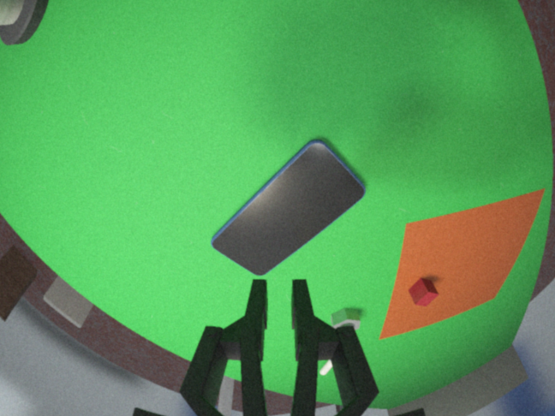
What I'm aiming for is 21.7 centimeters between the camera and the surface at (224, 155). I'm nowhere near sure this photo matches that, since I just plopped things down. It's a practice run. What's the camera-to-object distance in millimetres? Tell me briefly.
The depth of the surface at (224, 155) is 195 mm.
